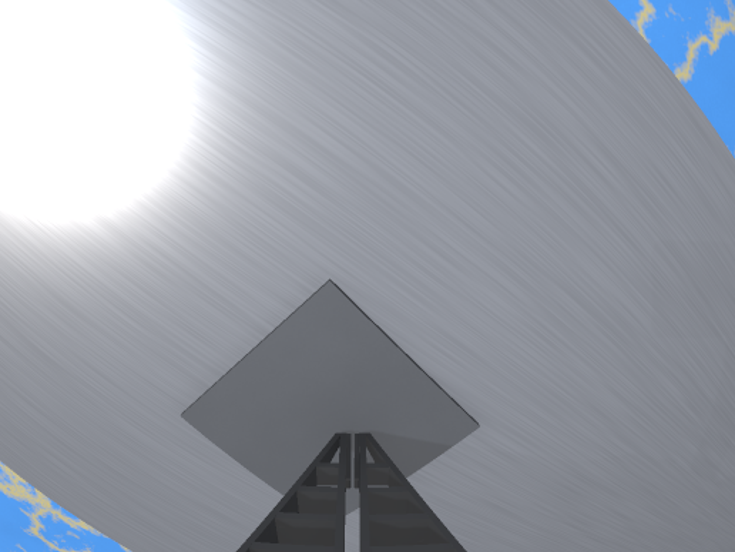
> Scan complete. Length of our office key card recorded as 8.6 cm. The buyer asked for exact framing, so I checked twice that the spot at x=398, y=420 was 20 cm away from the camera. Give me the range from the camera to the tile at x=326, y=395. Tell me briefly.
It's 19.5 cm away.
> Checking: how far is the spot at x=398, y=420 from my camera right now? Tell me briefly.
20 cm.
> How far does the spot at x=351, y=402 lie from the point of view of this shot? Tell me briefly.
The camera is 19.6 cm from the spot at x=351, y=402.
